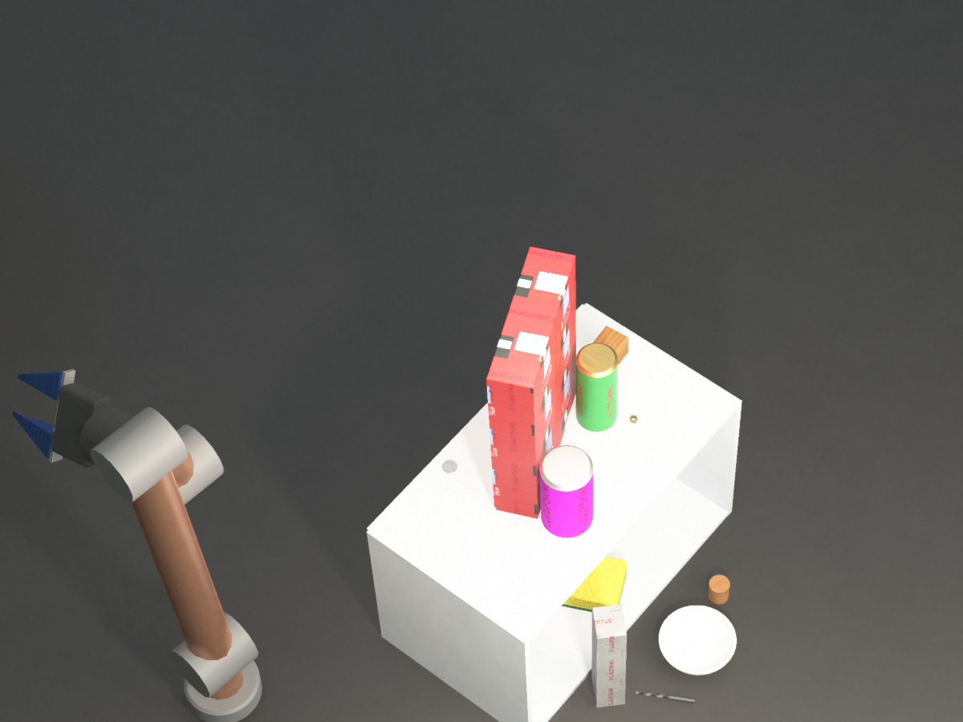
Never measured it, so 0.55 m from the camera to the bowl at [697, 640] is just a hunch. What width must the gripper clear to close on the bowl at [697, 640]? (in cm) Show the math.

Distance ≈ 333.3 cm
Edge pixels: (671, 613), (723, 666)
Apparent size = √((723 - 671)² + (666 - 613)²) = 74 px
Focal length ≈ 2490 px
Actual size = distance × apparent size / focal length = 333.3 × 74 / 2490 = 9.9 cm
